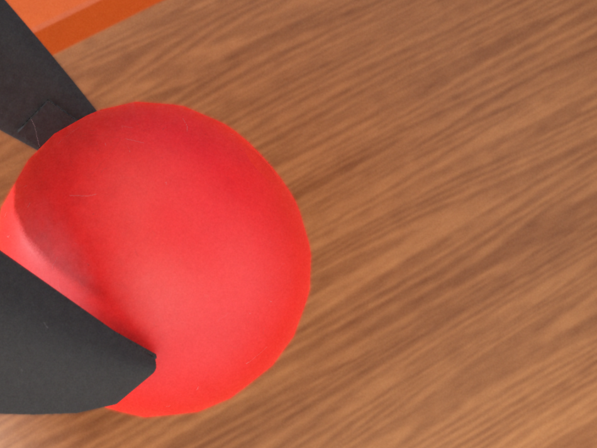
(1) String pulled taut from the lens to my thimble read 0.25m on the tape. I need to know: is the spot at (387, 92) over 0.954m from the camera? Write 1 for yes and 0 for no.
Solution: 1
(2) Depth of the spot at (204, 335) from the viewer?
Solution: 0.17m
